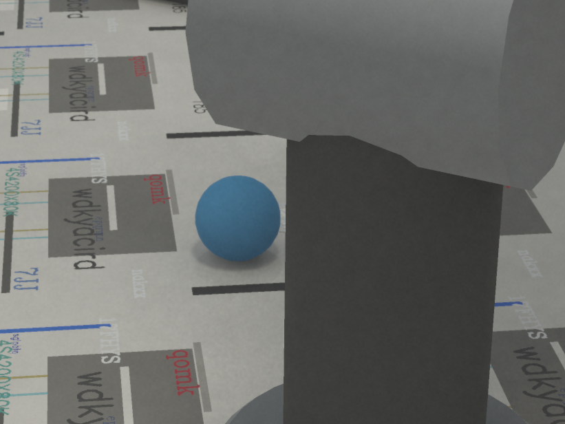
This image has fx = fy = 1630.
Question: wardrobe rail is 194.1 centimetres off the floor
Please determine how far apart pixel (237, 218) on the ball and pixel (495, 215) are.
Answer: That's roughly 24.8 centimetres.

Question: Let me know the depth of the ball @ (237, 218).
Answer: The ball @ (237, 218) sits about 73.7 centimetres away.

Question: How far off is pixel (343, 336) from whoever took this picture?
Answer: Somewhere near 50.2 centimetres.

